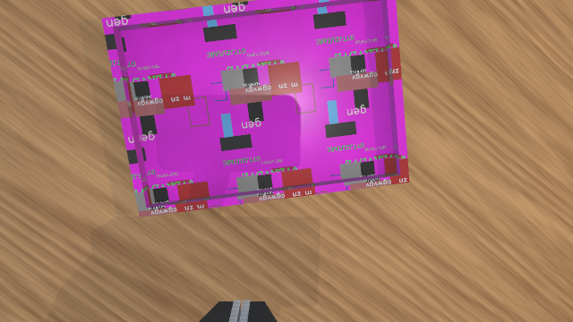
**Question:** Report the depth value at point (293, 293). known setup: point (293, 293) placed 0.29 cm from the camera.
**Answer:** It looks closer to 0.29 metres, so I'd double-check that 0.29 cm.

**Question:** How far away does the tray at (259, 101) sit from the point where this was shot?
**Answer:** 0.264 metres

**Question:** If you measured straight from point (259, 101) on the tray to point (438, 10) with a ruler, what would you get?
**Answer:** 0.153 metres

